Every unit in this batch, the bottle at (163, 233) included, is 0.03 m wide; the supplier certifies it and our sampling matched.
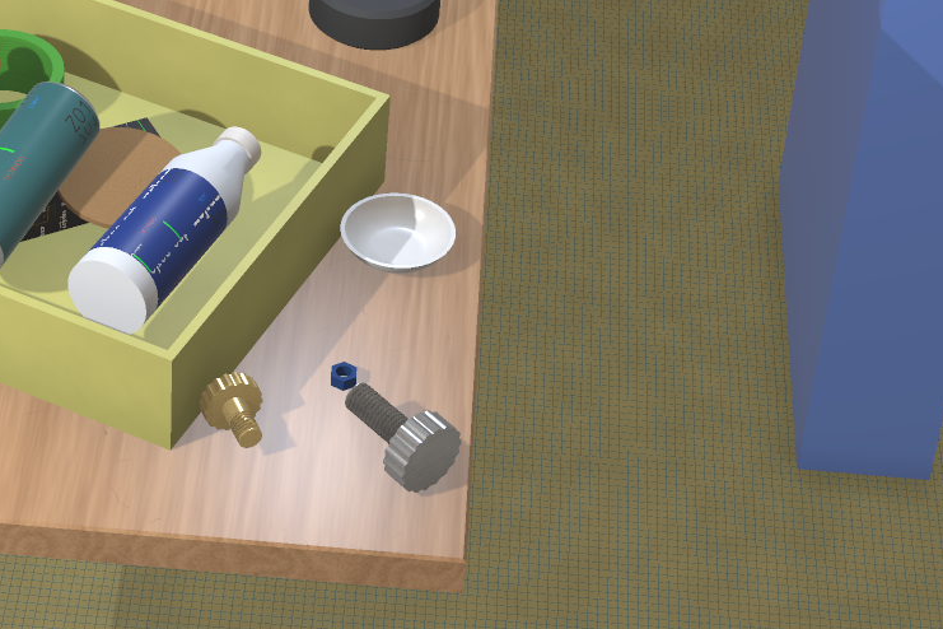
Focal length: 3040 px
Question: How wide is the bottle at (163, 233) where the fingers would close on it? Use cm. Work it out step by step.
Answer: Physical span = 3.0 cm (from the question)
So the width is 3.0 cm.
